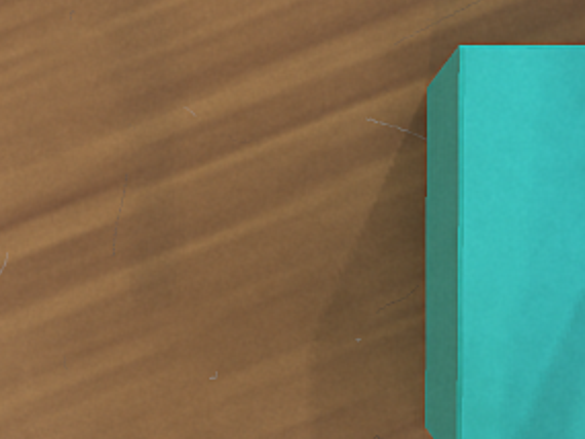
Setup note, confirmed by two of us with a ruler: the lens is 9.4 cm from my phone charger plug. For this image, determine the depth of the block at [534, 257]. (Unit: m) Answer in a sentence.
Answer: That's 0.153 m.
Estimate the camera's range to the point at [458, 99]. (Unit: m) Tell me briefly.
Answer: Estimated at 0.155 m.
